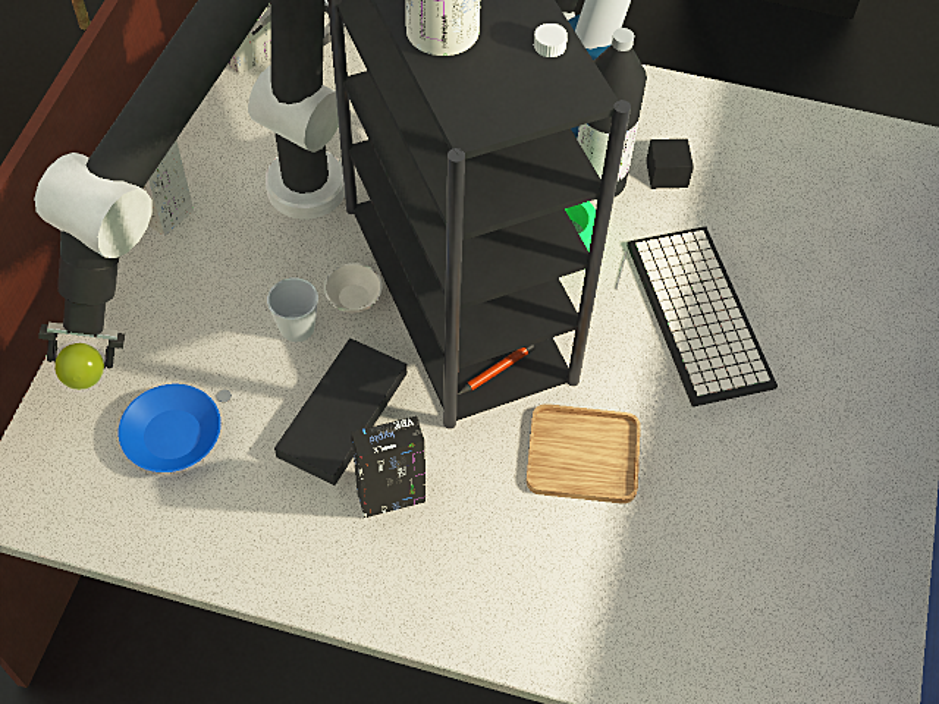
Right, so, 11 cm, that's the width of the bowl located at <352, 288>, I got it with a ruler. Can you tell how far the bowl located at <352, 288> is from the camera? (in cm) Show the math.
True size ~ 11.0 cm (your figure)
Edges: (324, 287), (380, 287)
Size in pixels = 380 - 324 = 56 px
Focal length ~ 1270 px
Distance from the camera = focal length * true size / size in pixels = 1270 * 11.0 / 56 = 249.5 cm
